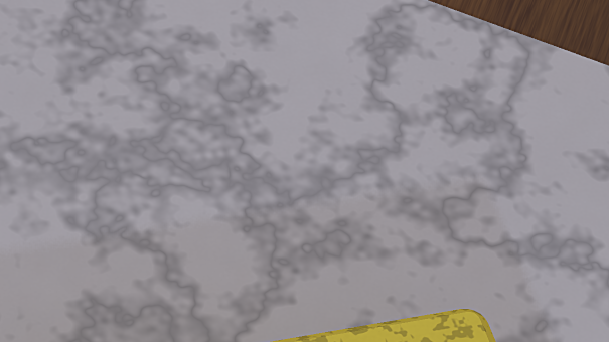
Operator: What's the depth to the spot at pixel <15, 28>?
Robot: 45.4cm
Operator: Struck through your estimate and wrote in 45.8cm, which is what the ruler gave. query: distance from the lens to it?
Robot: 45.8cm
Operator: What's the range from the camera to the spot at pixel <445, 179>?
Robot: 45.2cm
